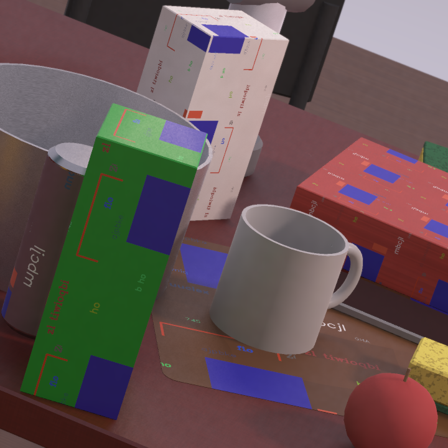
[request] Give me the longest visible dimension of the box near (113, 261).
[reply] It's about 0.2 m long.
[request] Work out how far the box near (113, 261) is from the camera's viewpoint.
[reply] About 1.24 m from the camera.
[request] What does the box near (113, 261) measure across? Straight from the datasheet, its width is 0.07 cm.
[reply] Roughly 0.07 m. The 0.07 cm figure must have the wrong number or unit.
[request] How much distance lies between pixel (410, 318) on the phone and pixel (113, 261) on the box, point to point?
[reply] roughly 0.41 m
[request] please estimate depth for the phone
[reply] About 1.59 m.
